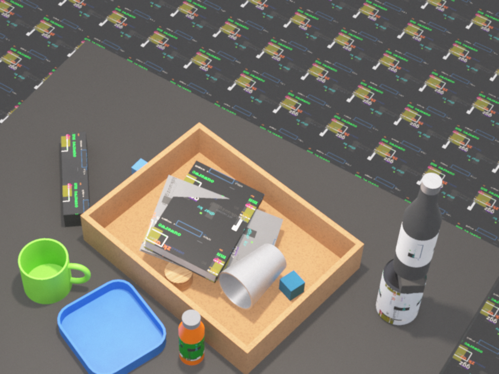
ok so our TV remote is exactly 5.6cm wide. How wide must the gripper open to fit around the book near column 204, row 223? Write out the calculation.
Depth ≈ 209.6 cm
Endpoints: (170, 201), (239, 240)
Span in the image = sqrt((239 - 170)^2 + (240 - 201)^2) = 79 px
Focal length ≈ 1190 px
Actual span = depth * span in the image / focal length = 209.6 * 79 / 1190 = 13.9 cm
